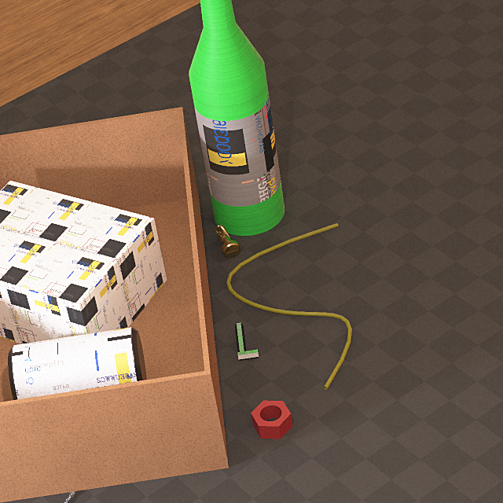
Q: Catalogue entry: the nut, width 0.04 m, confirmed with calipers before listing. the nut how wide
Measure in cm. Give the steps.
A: Actual size ≈ 4.0 cm (as stated)
So the width is 4.0 cm.
